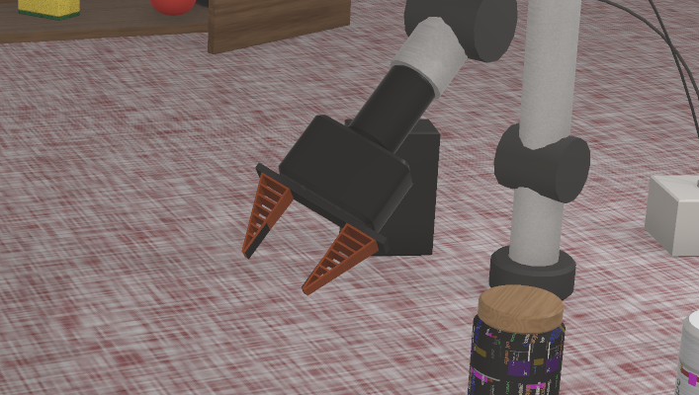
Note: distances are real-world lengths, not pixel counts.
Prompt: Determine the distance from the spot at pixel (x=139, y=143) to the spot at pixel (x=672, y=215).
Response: 699 mm

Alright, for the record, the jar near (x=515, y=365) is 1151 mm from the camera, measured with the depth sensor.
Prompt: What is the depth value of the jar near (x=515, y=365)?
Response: 1151 mm

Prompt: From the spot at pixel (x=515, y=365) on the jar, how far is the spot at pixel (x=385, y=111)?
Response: 243 mm

